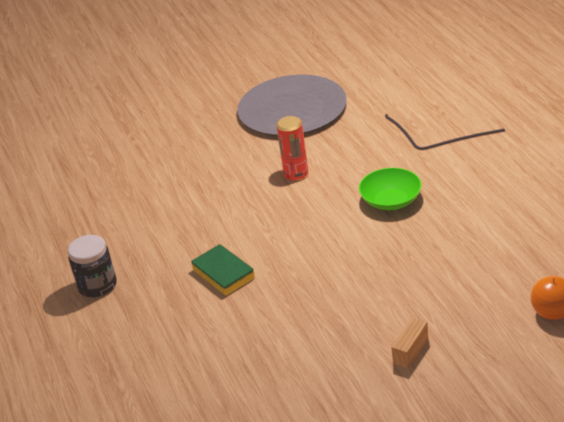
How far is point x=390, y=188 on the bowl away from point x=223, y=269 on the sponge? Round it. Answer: Around 0.4 meters.
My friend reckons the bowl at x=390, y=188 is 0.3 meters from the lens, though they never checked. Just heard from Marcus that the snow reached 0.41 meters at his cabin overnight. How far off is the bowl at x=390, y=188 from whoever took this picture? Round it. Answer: 2.4 meters, roughly.
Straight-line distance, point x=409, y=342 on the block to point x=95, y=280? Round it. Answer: About 0.6 meters, straight-line.
